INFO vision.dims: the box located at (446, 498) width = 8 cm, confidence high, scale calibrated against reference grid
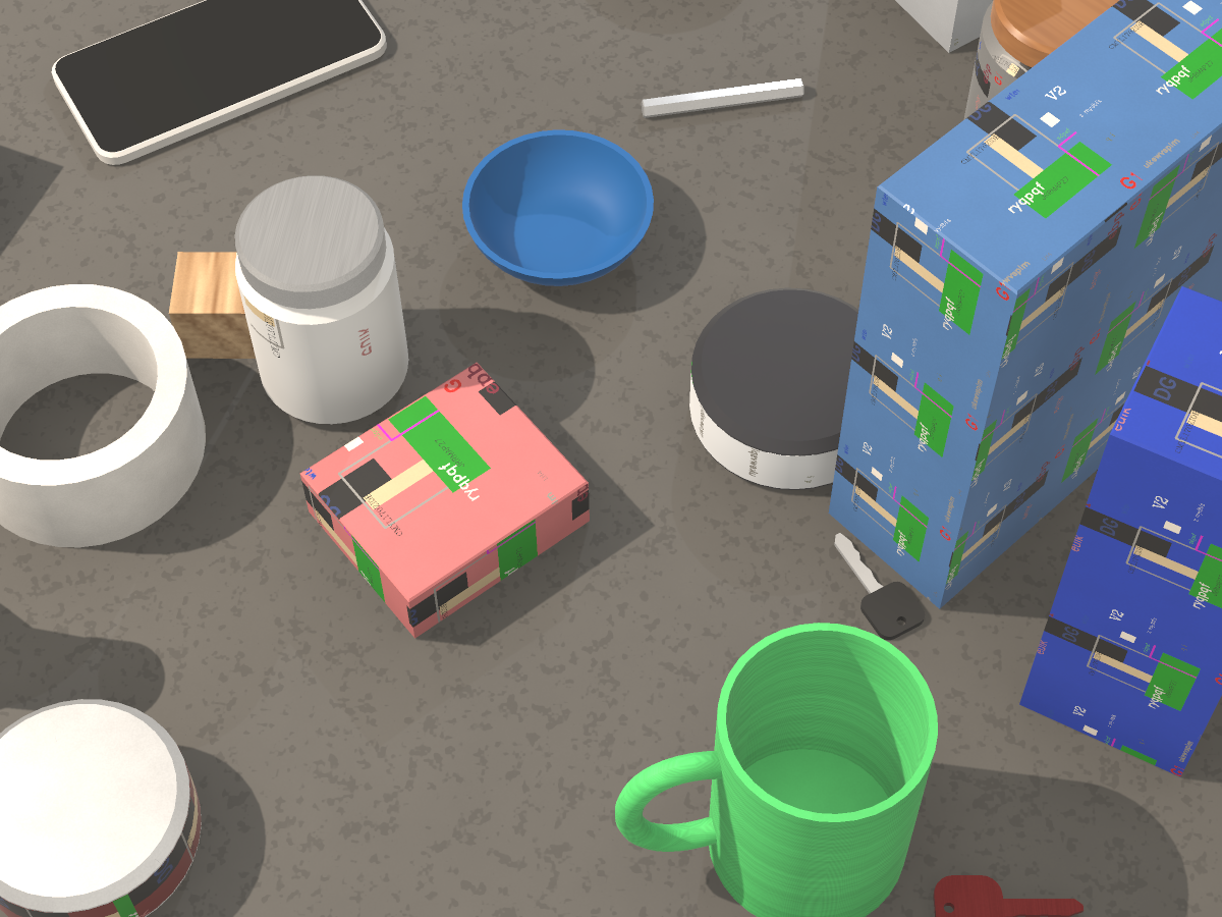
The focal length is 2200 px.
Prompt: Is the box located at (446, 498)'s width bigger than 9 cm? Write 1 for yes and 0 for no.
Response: 0

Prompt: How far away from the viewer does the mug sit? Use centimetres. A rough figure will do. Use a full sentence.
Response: The distance between the lens and the mug is 73 cm.

